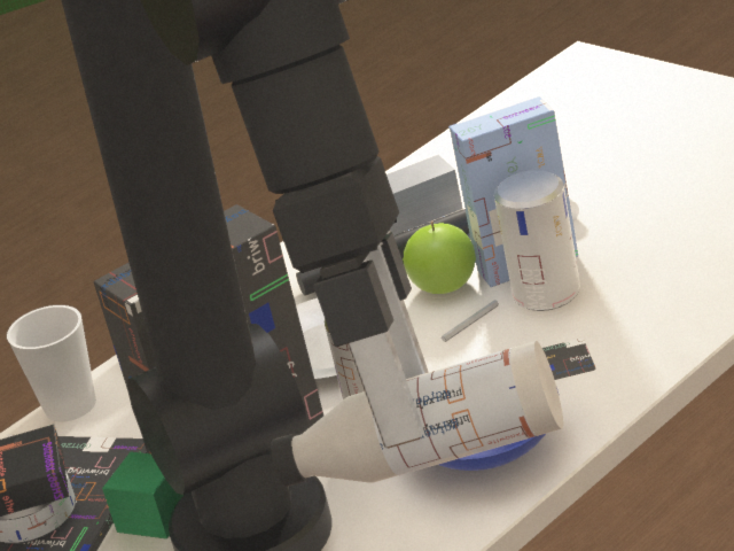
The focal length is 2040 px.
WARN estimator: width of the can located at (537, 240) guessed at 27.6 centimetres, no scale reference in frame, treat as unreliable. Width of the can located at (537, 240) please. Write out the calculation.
Depth ≈ 192.5 cm
Opposite edges: (503, 246), (571, 234)
Size in pixels = sqrt((571 - 503)^2 + (246 - 234)^2) = 69 px
Actual size = depth * size in pixels / focal length = 192.5 * 69 / 2040 = 6.5 cm
